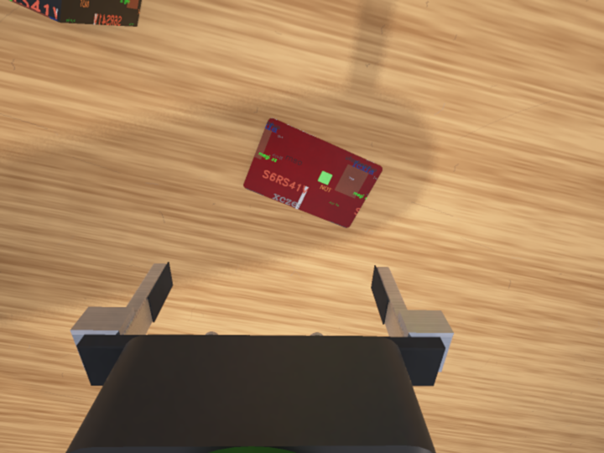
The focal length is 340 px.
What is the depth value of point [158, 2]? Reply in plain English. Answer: About 192 millimeters.
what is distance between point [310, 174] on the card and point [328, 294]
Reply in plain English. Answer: Straight line: 111 millimeters.
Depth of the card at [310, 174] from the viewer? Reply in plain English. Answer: Roughly 241 millimeters.
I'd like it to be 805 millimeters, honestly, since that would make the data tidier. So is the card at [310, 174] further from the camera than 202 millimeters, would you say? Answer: yes
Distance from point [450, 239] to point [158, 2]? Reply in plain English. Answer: About 252 millimeters, straight-line.
